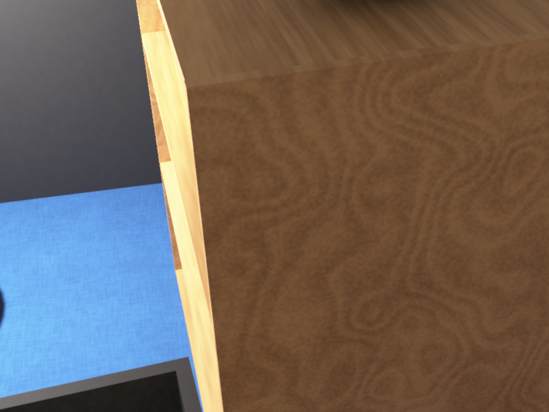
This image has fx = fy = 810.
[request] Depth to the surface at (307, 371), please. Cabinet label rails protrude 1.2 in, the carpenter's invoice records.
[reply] about 20.3 in
